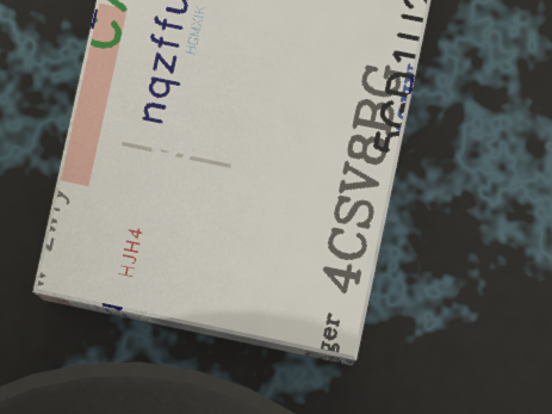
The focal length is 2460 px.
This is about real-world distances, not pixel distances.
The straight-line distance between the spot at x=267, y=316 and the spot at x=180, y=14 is 3 inches.
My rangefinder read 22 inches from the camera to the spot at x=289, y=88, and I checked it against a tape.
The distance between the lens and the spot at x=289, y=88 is 22 inches.
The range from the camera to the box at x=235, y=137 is 22 inches.
